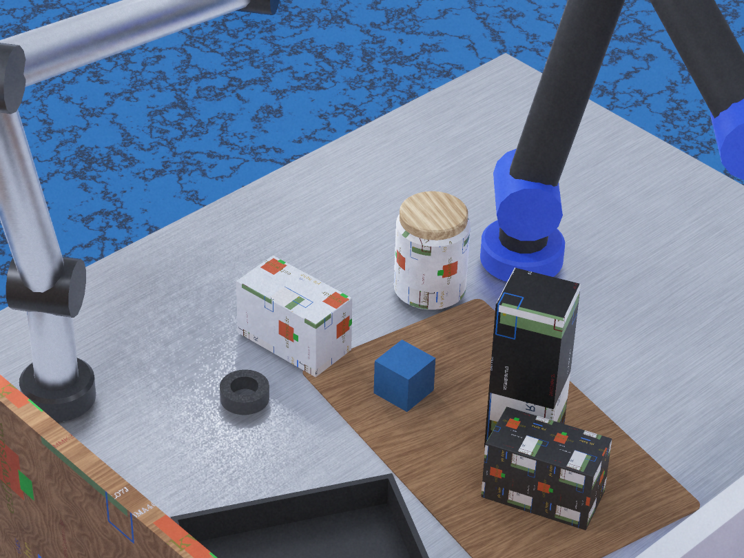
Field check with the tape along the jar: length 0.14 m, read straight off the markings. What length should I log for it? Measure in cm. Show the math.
Real span ~ 14.0 cm (from the question)
There's nothing to calculate: the length is 14.0 cm.
